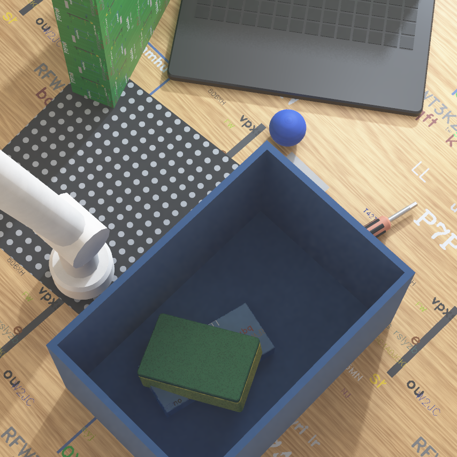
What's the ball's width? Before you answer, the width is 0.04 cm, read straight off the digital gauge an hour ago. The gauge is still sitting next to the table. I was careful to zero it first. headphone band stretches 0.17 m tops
That 0.04 cm doesn't fit this picture. I'd estimate 0.04 m.
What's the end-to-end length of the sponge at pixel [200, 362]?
0.12 m
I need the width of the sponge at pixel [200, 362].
0.08 m
